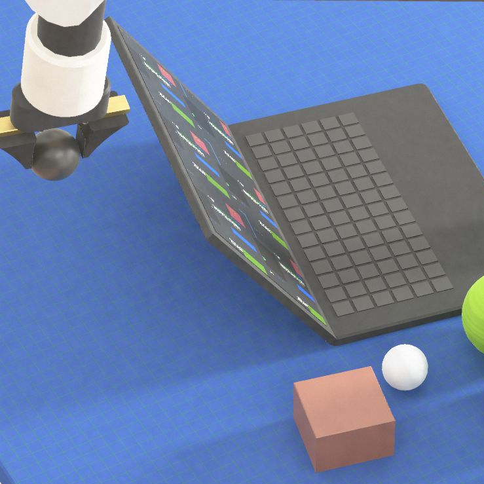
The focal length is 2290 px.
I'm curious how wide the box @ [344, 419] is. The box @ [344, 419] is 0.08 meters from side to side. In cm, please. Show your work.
Actual size = 8.0 cm (given)
There's nothing to calculate: the width is 8.0 cm.
